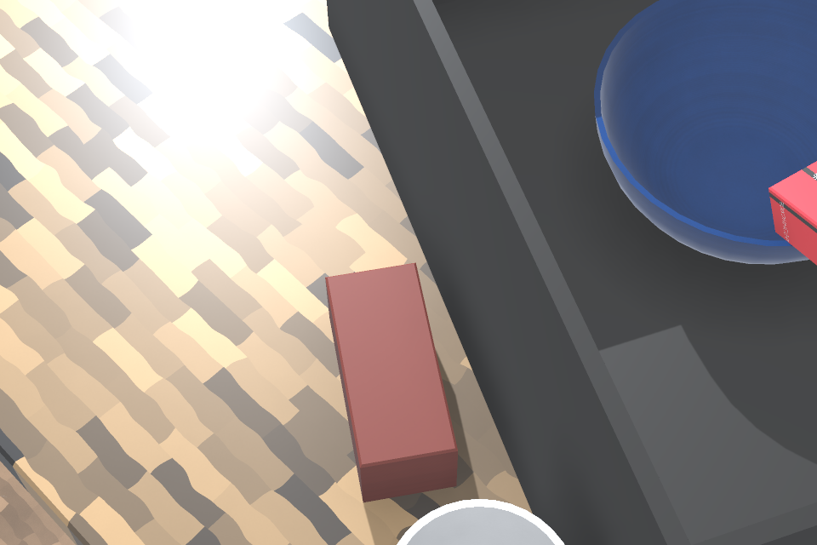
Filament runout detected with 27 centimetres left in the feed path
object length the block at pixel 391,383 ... 10 centimetres.
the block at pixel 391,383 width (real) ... 4 centimetres.
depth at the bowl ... 76 centimetres.
